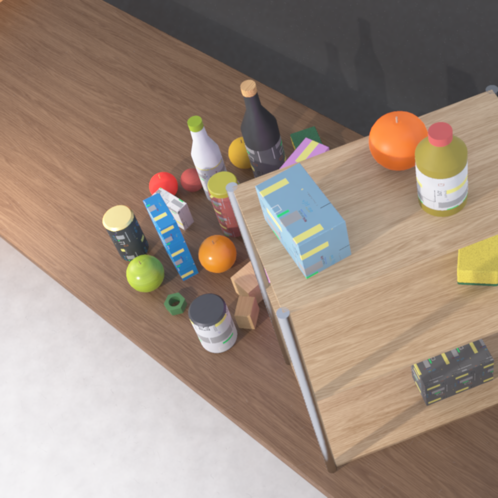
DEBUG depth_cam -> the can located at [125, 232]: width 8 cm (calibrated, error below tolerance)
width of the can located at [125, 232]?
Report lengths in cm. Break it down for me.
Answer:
Real span = 8.0 cm (as stated)
There's nothing to calculate: the width is 8.0 cm.
